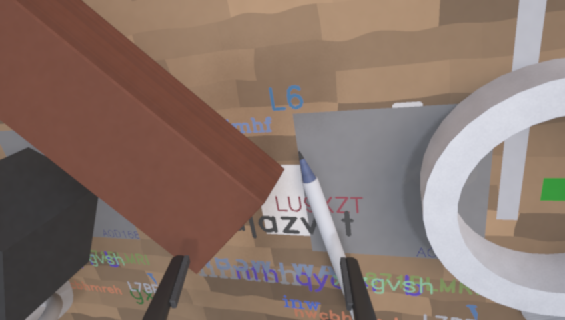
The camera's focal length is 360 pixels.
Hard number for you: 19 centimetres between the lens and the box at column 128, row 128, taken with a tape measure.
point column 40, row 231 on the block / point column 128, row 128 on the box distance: 10.5 centimetres
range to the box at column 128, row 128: 19 centimetres
